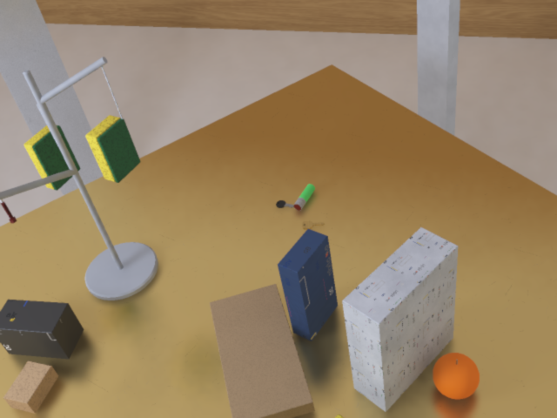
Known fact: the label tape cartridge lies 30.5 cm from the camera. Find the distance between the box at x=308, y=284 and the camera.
96.8 cm
